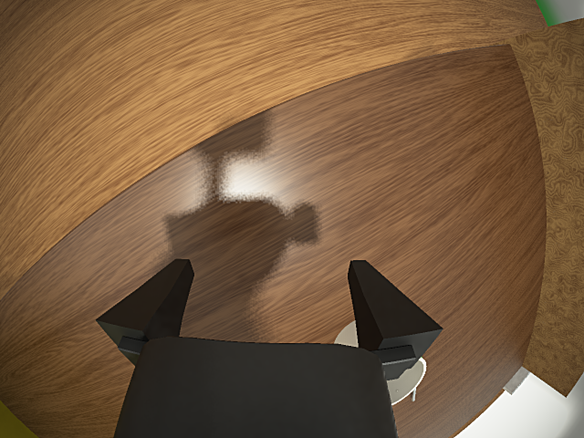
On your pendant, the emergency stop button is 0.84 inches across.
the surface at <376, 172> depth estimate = 9.1 inches.
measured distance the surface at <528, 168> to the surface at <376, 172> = 14.2 inches.
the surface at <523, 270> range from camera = 13.8 inches.
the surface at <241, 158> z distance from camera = 7.9 inches.
